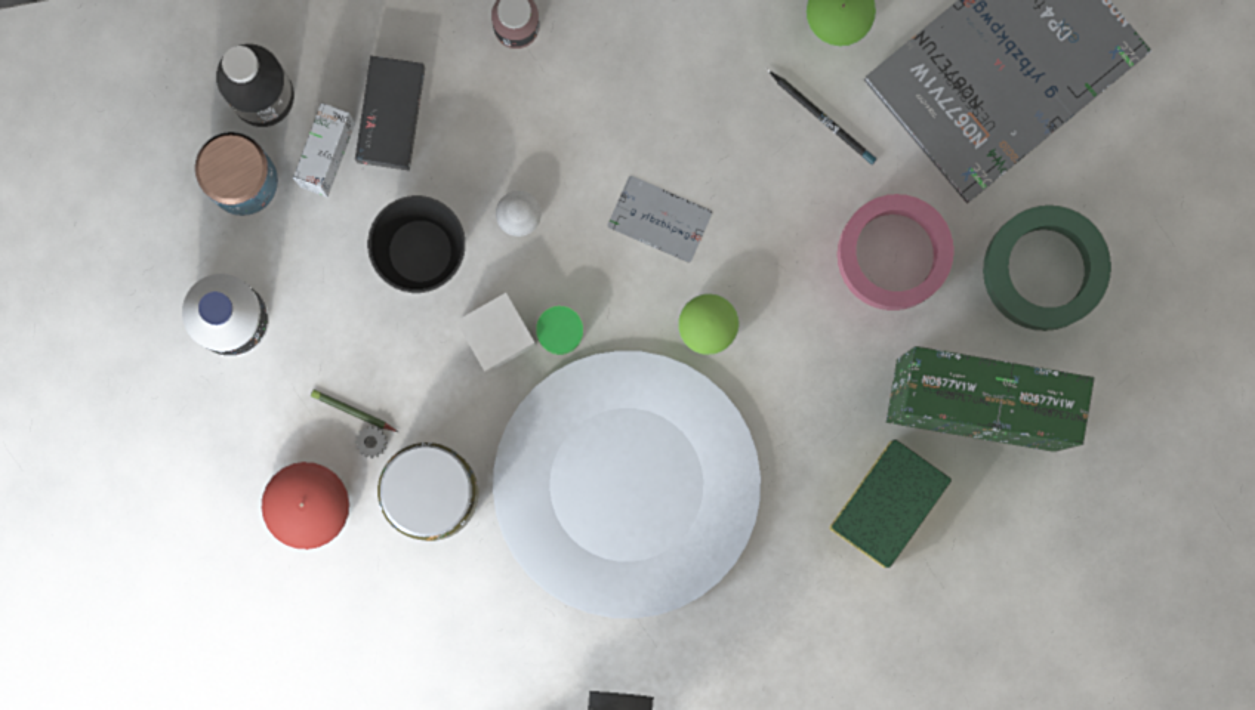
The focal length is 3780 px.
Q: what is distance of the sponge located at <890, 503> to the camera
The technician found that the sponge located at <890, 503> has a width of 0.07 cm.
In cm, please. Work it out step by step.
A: 0.07 cm can't be right, so I'll go by the picture.
Real size ≈ 6.7 cm
Opposite edges: (860, 482), (919, 524)
Apparent size = √((919 − 860)² + (524 − 482)²) = 72 px
Distance from the camera = focal length × real size / apparent size = 3780 × 6.7 / 72 = 351.8 cm
